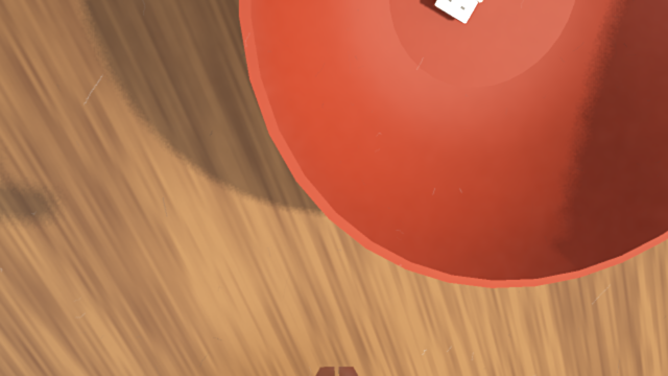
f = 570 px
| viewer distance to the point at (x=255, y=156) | 23.1 centimetres. |
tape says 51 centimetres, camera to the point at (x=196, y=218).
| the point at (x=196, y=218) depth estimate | 51 centimetres. |
